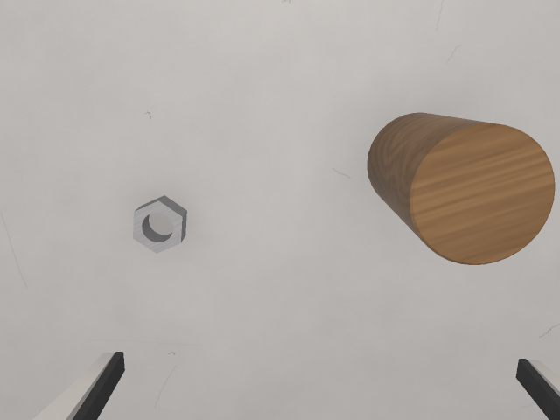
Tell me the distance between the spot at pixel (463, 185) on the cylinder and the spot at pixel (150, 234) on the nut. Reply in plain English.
~16.4 centimeters
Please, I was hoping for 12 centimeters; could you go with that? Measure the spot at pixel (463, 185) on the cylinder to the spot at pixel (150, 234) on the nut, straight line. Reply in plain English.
I'd say 16.4 centimeters.
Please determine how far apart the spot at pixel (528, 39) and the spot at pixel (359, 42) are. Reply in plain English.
They're about 8.6 centimeters apart.
